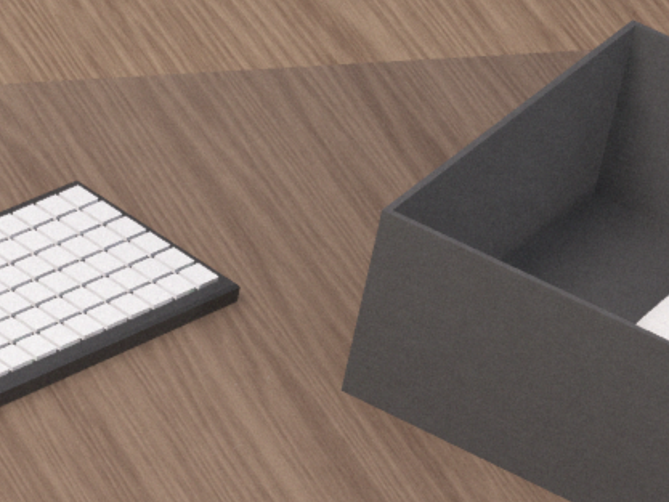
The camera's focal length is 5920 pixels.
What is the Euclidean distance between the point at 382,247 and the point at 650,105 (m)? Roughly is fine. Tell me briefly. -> Around 0.3 meters.
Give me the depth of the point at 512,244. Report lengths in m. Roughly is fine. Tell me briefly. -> Estimated at 3.4 meters.
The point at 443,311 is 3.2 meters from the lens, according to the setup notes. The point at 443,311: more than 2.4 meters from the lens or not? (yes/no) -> Yes.
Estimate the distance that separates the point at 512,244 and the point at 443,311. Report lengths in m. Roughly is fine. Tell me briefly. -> I get 0.2 meters.
